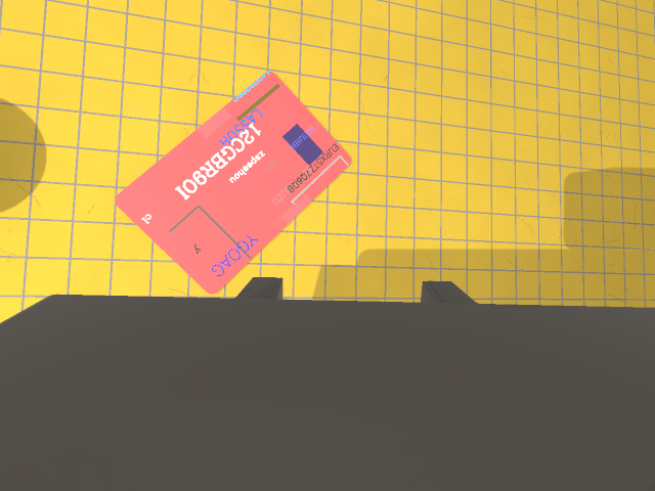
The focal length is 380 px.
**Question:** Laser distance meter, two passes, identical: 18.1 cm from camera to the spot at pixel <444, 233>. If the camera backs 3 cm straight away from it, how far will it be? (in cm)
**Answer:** 21.1 cm.

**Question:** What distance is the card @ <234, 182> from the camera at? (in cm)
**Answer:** 15.7 cm.

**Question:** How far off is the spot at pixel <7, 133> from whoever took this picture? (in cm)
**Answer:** 13.9 cm.

